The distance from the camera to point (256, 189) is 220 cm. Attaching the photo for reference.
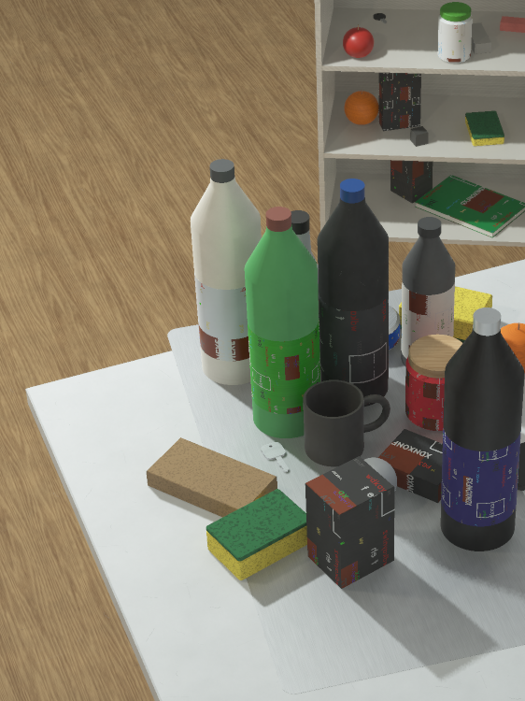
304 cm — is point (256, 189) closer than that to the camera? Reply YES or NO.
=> YES
